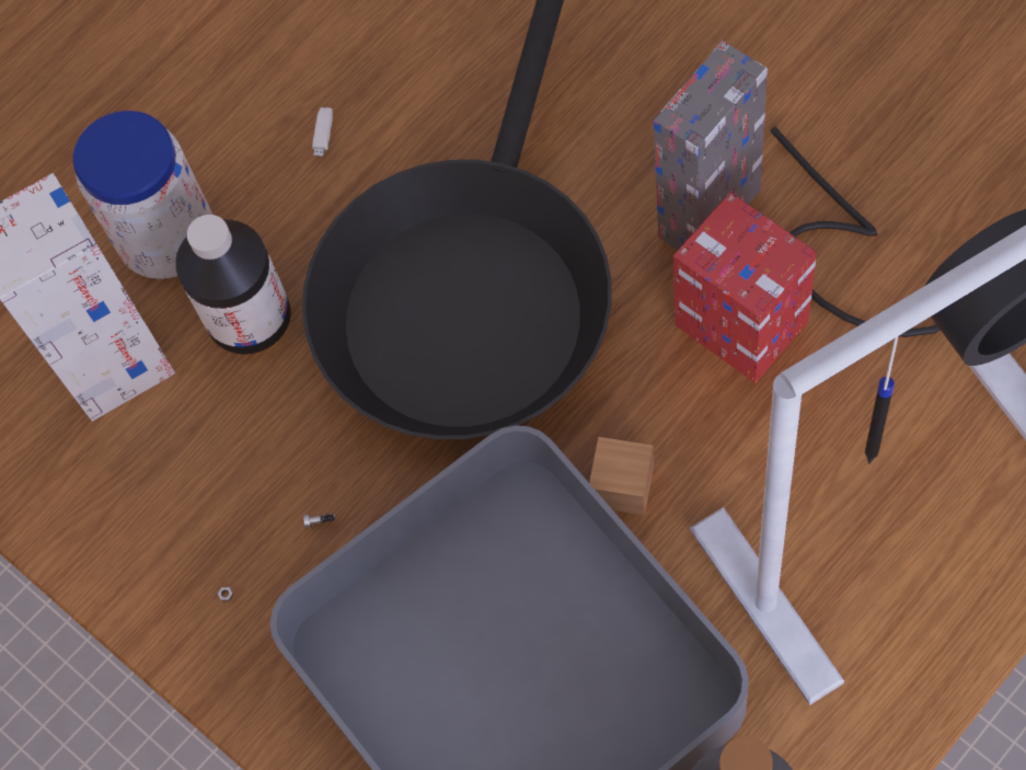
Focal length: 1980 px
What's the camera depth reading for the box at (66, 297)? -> 138 cm.
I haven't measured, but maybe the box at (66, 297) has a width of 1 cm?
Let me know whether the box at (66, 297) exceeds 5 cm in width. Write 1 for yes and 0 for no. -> 1
